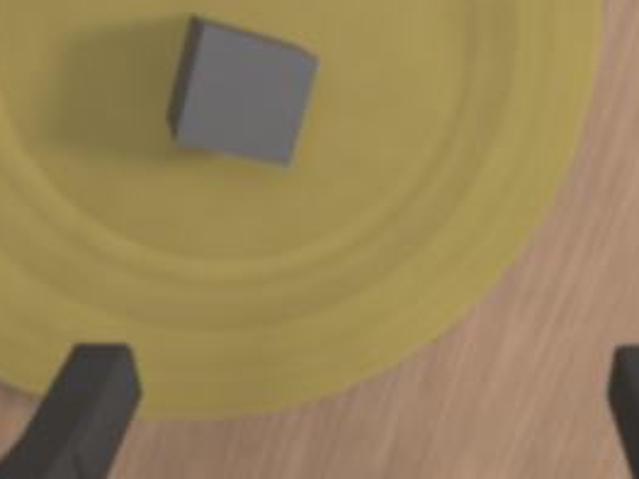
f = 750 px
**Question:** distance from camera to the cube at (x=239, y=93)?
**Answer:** 0.218 metres

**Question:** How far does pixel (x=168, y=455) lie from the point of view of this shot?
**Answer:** 0.302 metres

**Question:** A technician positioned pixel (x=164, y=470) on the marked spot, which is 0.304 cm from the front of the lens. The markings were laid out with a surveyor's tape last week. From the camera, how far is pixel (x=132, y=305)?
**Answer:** 0.265 metres

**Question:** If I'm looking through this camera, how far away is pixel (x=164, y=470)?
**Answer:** About 0.304 metres, going by the photo. Is 0.304 cm a typo?

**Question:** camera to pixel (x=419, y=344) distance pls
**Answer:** 0.291 metres

